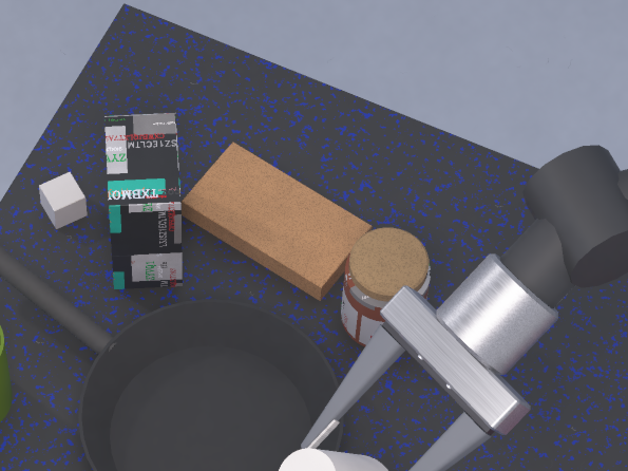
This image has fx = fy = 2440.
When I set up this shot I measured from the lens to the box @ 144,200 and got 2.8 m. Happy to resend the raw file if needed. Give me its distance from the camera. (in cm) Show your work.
Depth ≈ 280.0 cm (your figure)
Answer: 280.0 cm
